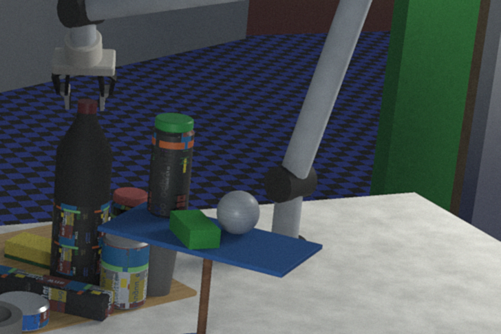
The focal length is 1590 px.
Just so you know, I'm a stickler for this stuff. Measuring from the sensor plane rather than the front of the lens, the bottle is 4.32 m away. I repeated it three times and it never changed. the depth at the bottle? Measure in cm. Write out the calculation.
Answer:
Distance from the camera ≈ 432.0 cm (your figure)
No estimate is needed, so the answer is 432.0 cm.
